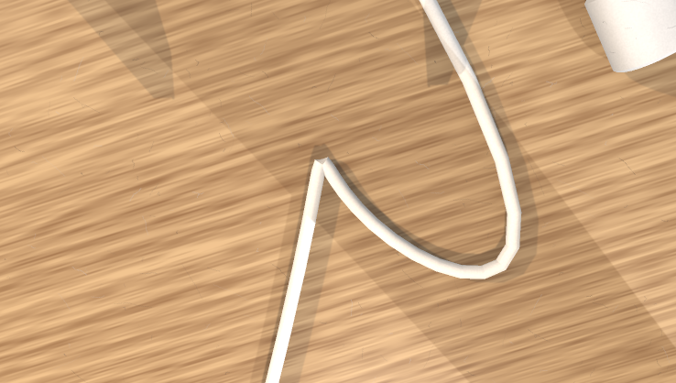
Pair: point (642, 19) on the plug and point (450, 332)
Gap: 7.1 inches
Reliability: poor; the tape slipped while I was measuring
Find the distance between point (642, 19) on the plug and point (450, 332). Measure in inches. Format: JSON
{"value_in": 5.8}
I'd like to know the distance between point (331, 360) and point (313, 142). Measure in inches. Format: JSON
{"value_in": 3.9}
